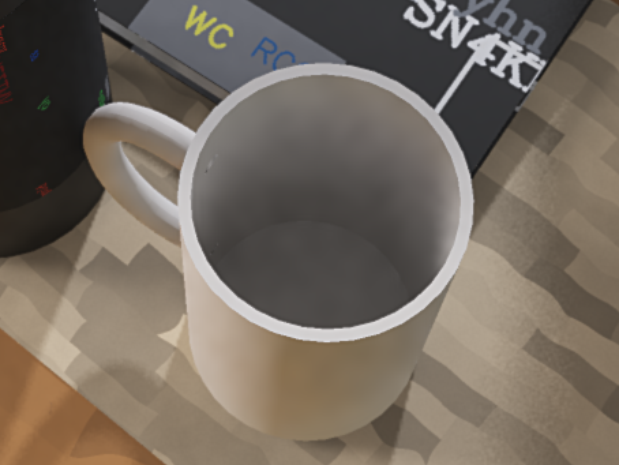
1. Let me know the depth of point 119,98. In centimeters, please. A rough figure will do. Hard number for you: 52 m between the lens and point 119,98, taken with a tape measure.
About 52 cm, going by the photo. Is 52 m a typo?
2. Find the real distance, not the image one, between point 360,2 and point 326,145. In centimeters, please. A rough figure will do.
9 cm.
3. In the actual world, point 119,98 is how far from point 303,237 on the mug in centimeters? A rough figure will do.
7 cm.
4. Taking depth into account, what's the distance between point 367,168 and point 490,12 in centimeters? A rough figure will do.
9 cm.
